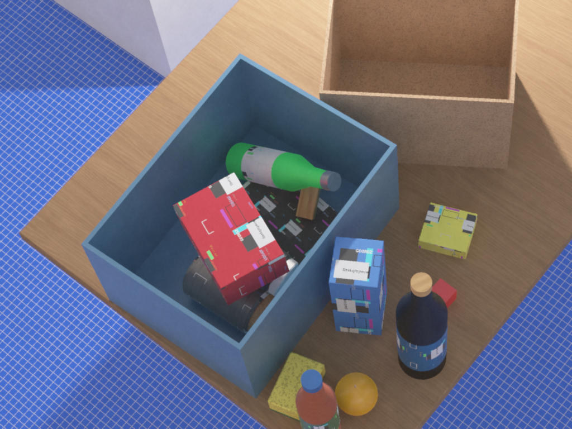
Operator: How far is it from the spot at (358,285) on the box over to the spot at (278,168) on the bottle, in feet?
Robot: Approximately 0.9 ft
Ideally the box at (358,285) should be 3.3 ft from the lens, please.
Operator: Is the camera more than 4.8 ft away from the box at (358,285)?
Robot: Yes
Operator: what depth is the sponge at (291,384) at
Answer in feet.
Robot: Approximately 7.6 ft
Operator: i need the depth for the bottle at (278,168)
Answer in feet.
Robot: Approximately 7.8 ft
